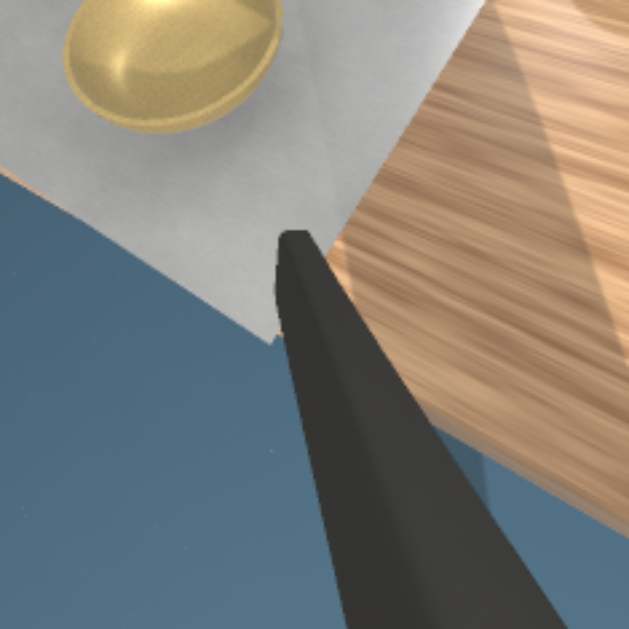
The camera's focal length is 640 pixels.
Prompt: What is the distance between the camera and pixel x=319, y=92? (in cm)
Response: 28.2 cm

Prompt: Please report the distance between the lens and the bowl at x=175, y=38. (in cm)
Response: 29.3 cm

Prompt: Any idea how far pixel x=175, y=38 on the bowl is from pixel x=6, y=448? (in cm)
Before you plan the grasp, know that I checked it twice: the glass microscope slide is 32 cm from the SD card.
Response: 80.8 cm

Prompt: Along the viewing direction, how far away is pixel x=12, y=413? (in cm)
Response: 94.2 cm

